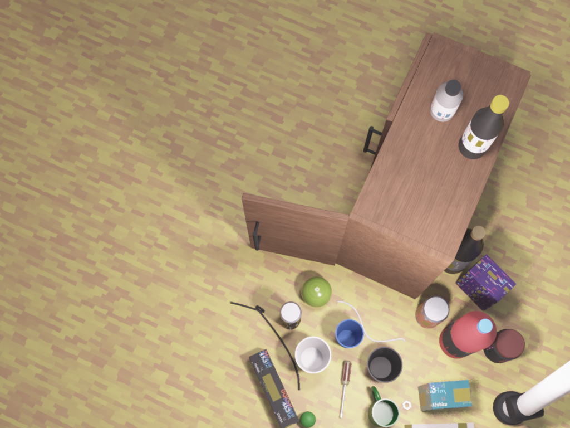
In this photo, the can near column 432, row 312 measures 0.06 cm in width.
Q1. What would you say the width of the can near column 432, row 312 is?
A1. Roughly 0.06 metres. The 0.06 cm figure must have the wrong number or unit.

